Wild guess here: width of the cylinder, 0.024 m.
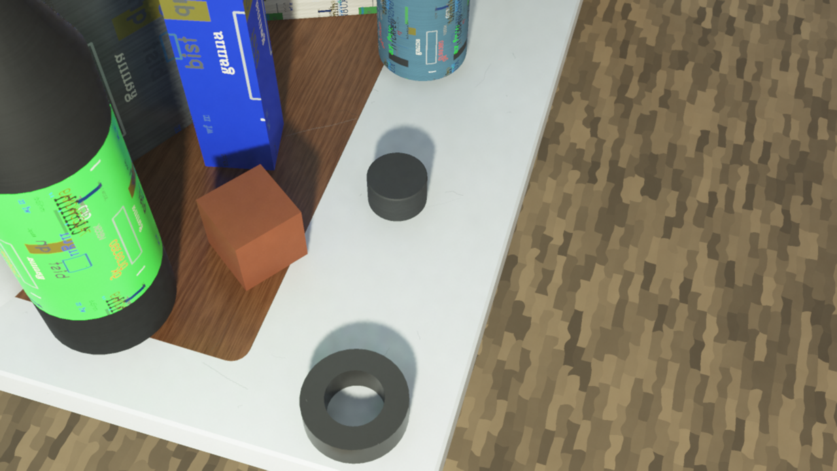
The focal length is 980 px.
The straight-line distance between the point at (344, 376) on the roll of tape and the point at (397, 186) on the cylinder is 0.124 m.
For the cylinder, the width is 0.036 m.
